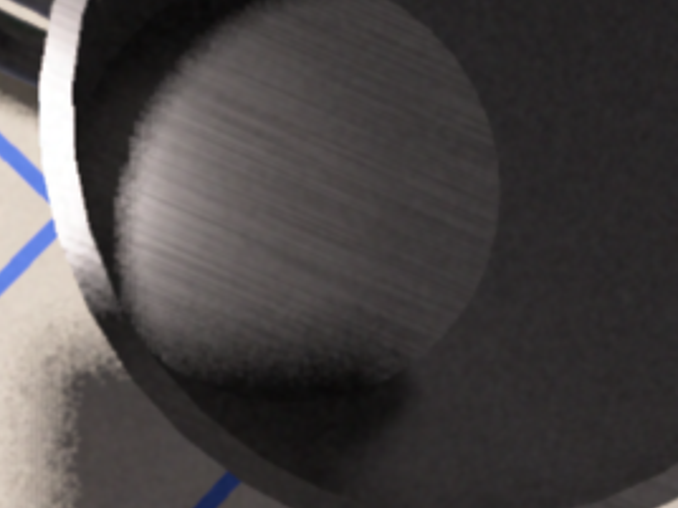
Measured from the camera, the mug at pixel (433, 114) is 0.212 m away.
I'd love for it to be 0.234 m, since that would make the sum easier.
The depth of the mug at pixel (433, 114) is 0.212 m.
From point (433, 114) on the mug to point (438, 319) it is 0.039 m.
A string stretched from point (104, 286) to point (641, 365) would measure 0.073 m.
